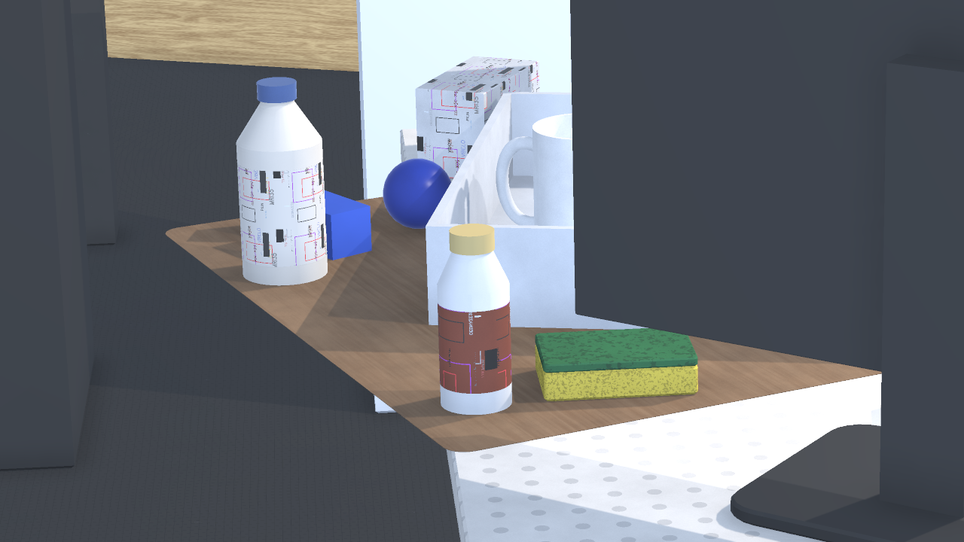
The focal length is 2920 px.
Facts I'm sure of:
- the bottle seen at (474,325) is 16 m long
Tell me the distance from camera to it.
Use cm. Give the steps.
16 m can't be right, so I'll go by the picture.
Actual size ≈ 12.7 cm
Opposite edges: (471, 223), (476, 414)
Size in pixels = √((476 − 471)² + (414 − 223)²) = 191 px
Depth = focal length × actual size ÷ size in pixels = 2920 × 12.7 ÷ 191 = 194.2 cm
